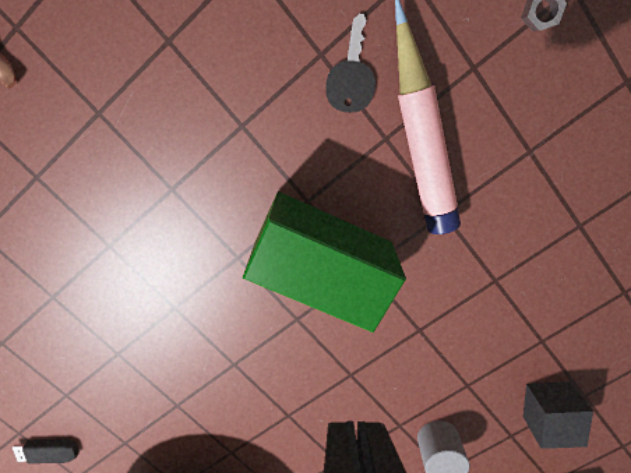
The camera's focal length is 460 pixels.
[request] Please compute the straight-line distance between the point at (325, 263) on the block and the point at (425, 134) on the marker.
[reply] About 84 mm.
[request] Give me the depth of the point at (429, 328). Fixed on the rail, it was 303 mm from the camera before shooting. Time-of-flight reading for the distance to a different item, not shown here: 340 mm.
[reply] The depth is 303 mm.
